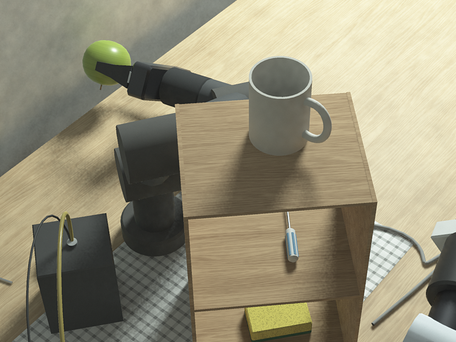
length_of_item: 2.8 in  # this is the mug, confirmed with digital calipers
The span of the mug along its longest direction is 2.8 in.
